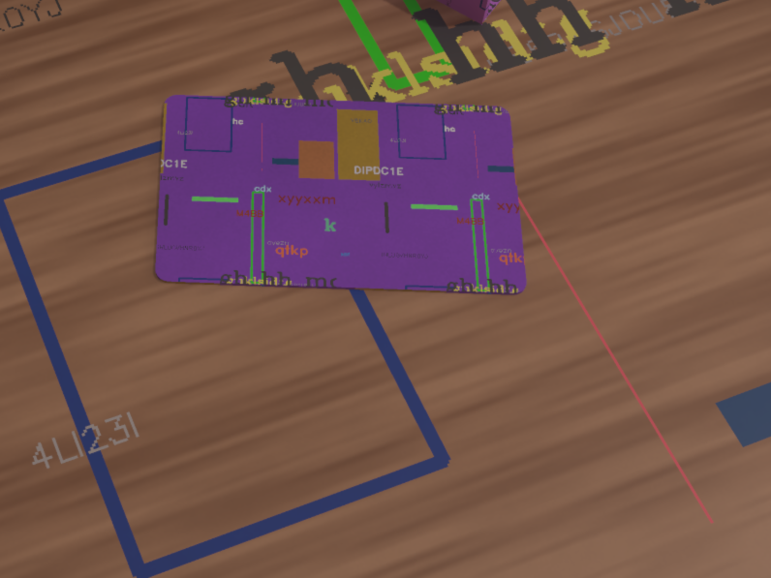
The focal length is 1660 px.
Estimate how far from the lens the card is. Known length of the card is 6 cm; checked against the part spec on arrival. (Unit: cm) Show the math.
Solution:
Physical size: about 6.0 cm, as given
Edges: (160, 188), (517, 200)
Apparent size = sqrt((517 - 160)^2 + (200 - 188)^2) = 357 px
Distance from the camera = focal length * physical size / apparent size = 1660 * 6.0 / 357 = 27.9 cm
